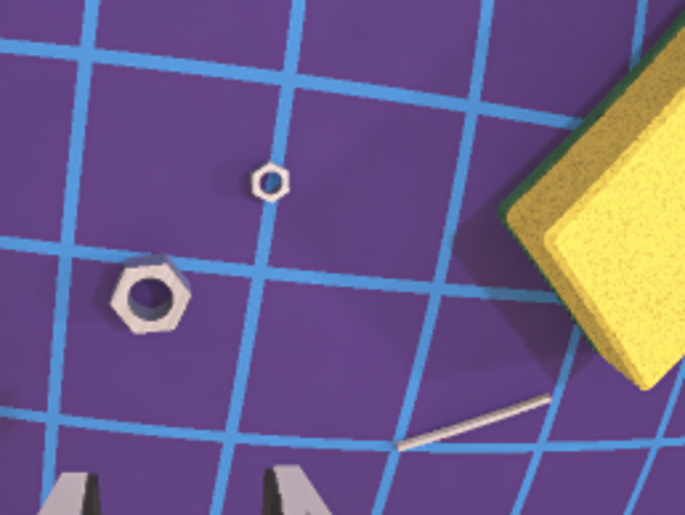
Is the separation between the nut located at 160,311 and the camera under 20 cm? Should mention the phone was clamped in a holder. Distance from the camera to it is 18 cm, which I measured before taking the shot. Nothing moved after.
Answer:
Yep
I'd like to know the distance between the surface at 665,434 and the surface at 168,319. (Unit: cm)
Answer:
17.1 cm
